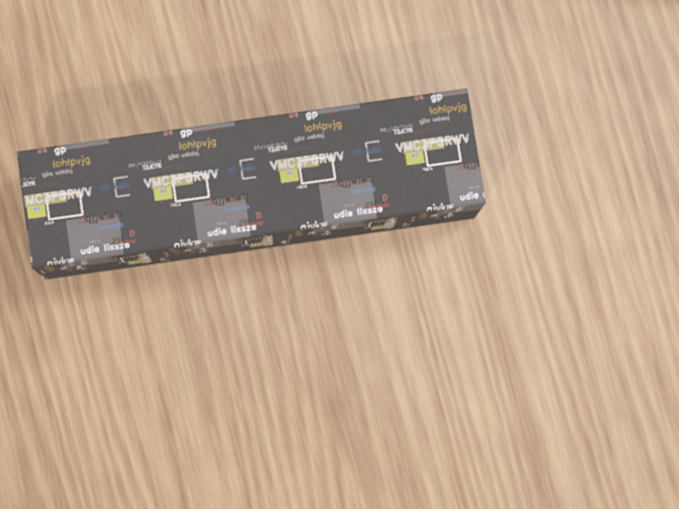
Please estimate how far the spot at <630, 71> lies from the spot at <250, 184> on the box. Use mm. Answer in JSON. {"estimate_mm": 176}
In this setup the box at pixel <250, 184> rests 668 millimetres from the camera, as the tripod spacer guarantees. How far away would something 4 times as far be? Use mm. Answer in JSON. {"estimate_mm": 2672}
